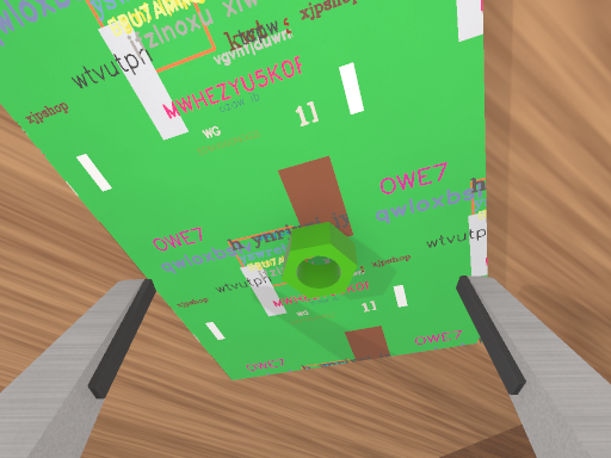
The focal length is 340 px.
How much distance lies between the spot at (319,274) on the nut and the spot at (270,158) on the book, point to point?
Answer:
5.2 cm
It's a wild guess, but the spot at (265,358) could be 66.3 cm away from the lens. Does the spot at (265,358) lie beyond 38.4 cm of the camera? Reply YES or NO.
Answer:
NO
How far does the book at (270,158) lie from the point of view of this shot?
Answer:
11.5 cm
